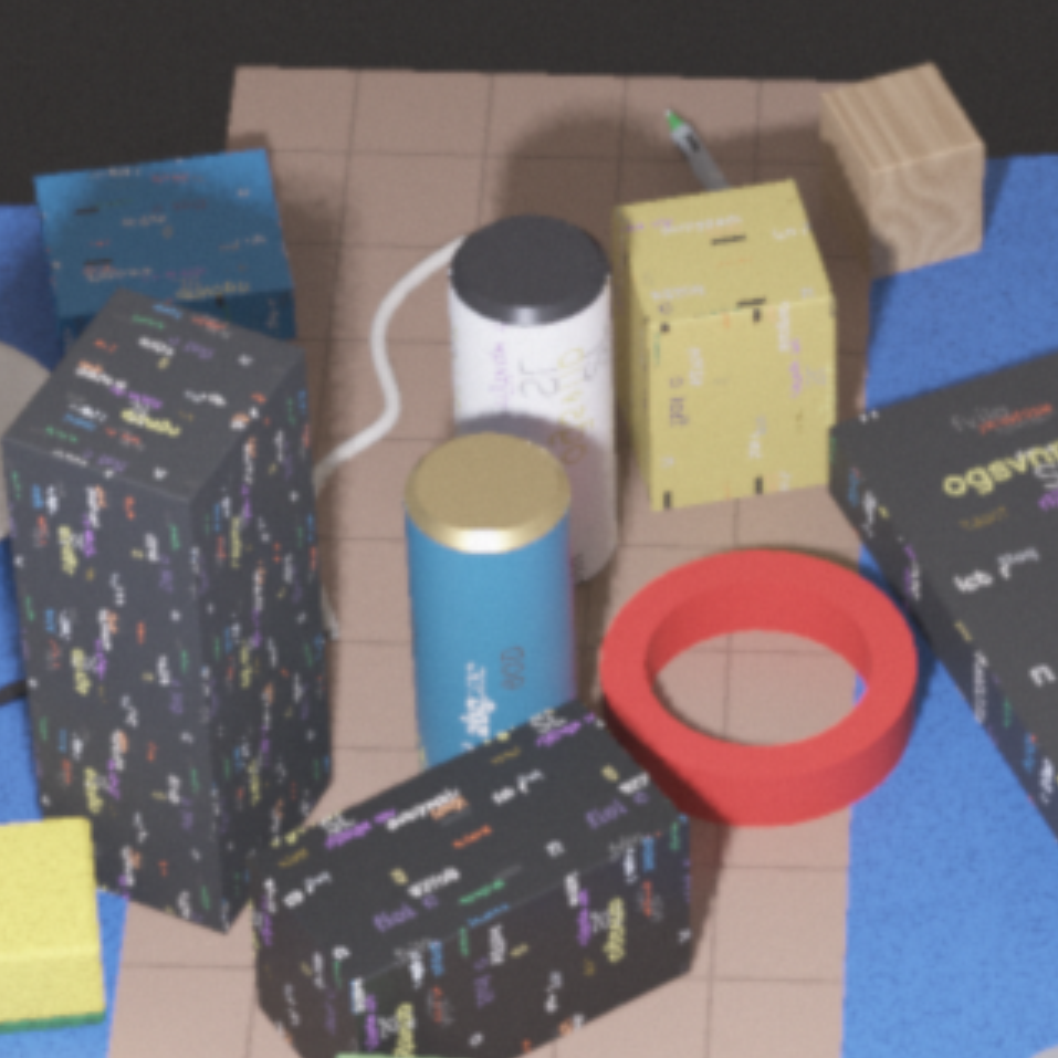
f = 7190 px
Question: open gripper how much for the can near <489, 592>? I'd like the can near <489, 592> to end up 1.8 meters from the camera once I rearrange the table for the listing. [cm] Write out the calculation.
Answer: Depth ≈ 230.5 cm
Opposite edges: (408, 605), (571, 597)
Size in pixels = √((571 − 408)² + (605 − 597)²) = 163 px
Actual size = depth × size in pixels ÷ focal length = 230.5 × 163 ÷ 7190 = 5.2 cm
